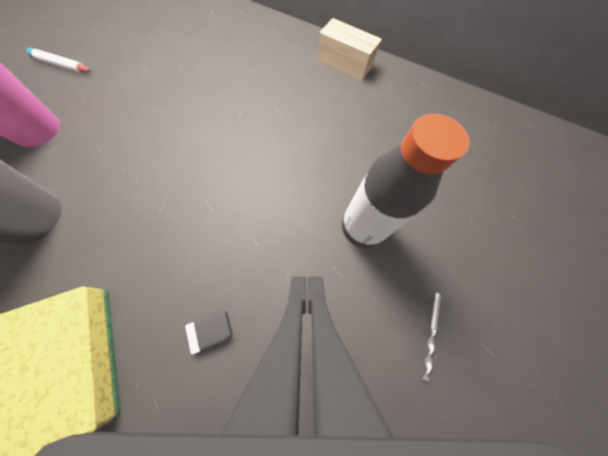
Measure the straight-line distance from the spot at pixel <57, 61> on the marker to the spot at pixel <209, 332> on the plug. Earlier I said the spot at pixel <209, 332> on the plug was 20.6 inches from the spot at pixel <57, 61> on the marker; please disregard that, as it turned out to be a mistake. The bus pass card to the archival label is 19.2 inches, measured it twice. About 16.1 inches.
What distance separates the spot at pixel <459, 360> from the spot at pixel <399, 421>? roughly 3 inches
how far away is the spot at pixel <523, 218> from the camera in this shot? About 10.3 inches from the camera.
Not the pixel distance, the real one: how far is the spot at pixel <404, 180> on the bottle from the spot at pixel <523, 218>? Close to 9.2 inches.
